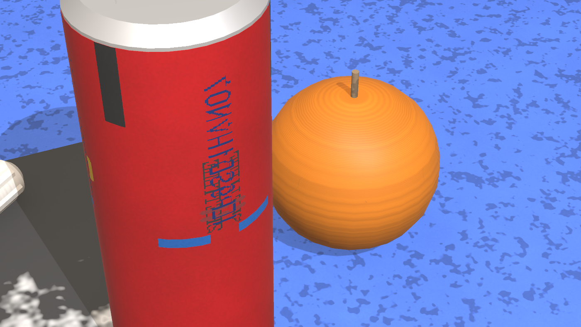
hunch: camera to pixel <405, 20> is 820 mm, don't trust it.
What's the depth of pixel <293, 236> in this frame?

About 371 mm

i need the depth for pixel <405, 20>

About 494 mm

